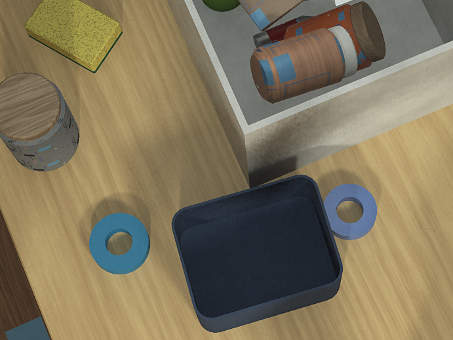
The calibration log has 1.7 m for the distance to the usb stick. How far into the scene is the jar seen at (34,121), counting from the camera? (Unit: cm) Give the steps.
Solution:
Physical span ≈ 8.1 cm
Edge pixels: (1, 138), (67, 105)
Span in the image = √((67 − 1)² + (138 − 105)²) = 74 px
Focal length ≈ 1290 px
Distance from the camera = focal length × physical span / span in the image = 1290 × 8.1 / 74 = 141.2 cm
